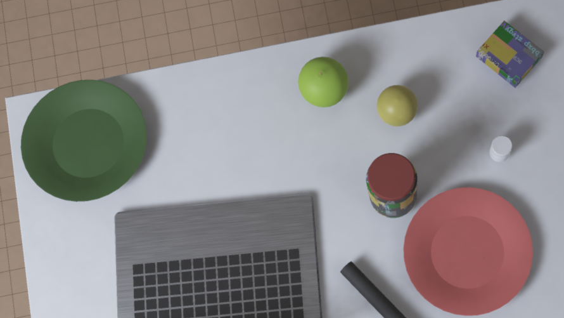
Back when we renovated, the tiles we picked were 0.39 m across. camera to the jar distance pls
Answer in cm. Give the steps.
Physical span ≈ 7.2 cm
Edge pixels: (367, 185), (416, 185)
Span in pixels = 416 - 367 = 49 px
Focal length ≈ 910 px
Depth = focal length * physical span / span in pixels = 910 * 7.2 / 49 = 133.7 cm
